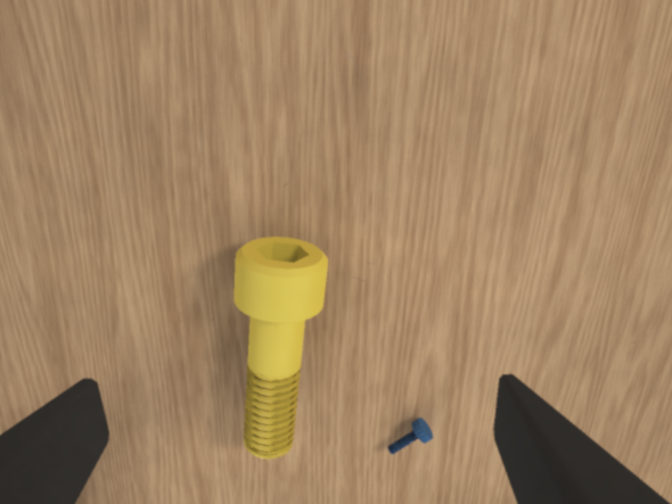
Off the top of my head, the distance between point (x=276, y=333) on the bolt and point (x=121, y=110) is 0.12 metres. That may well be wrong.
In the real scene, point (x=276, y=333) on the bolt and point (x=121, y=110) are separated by 0.091 metres, point to point.
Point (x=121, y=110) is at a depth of 0.178 metres.
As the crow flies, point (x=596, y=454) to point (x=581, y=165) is 0.126 metres.
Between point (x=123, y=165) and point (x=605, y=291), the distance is 0.179 metres.
